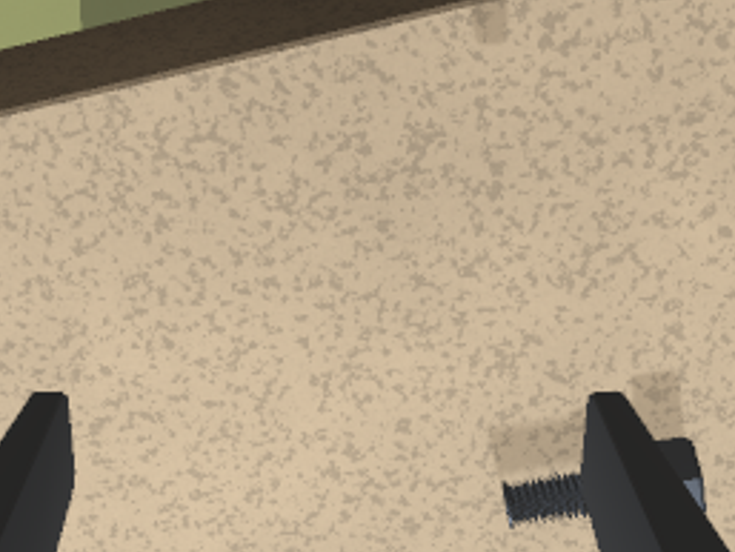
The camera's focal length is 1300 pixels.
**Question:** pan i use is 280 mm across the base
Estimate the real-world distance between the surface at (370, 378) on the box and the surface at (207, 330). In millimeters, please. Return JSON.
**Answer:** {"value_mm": 27}

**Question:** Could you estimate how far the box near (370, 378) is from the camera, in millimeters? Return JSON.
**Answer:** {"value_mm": 206}

